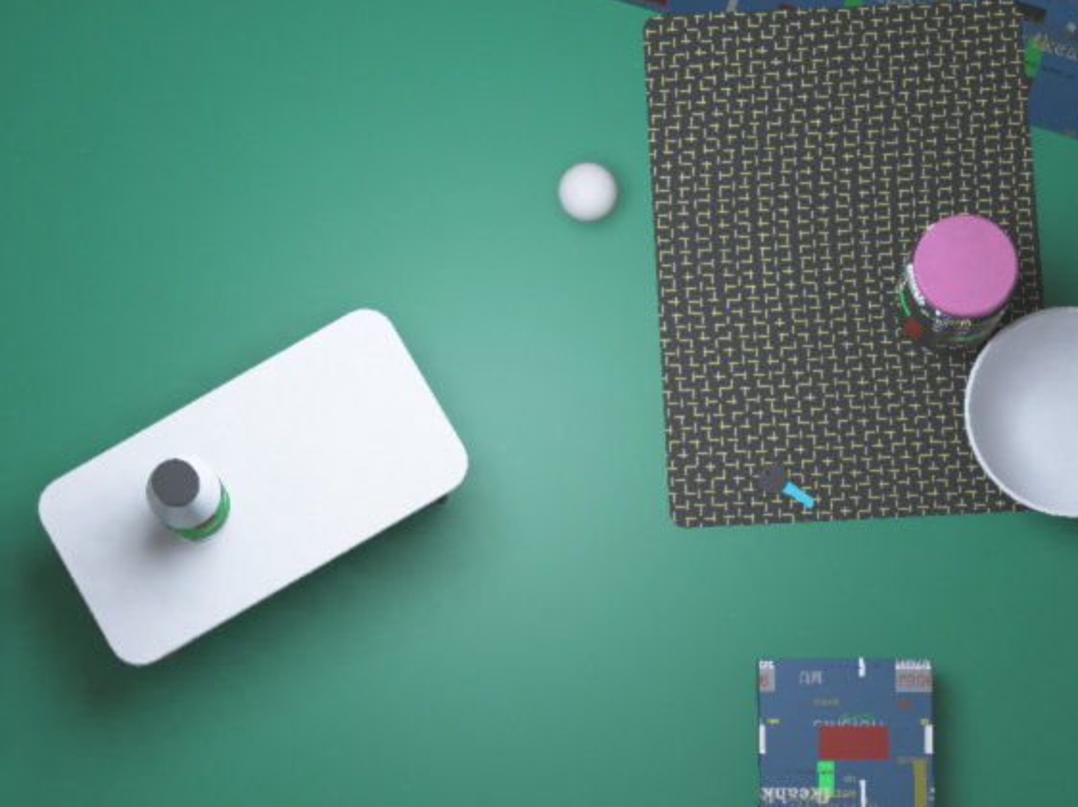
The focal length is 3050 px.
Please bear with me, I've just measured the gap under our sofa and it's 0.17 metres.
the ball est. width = 0.04 metres
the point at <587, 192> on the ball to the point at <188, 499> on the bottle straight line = 0.4 metres
